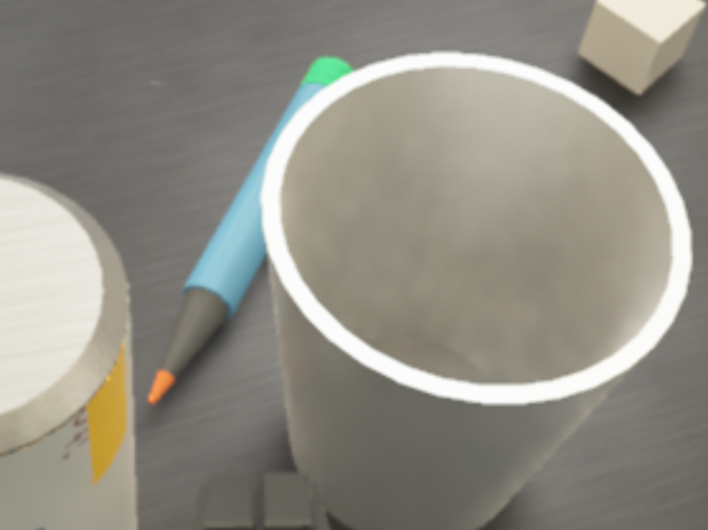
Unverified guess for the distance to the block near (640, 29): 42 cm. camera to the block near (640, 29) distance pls 41.1 cm
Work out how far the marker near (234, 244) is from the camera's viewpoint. 36.1 cm
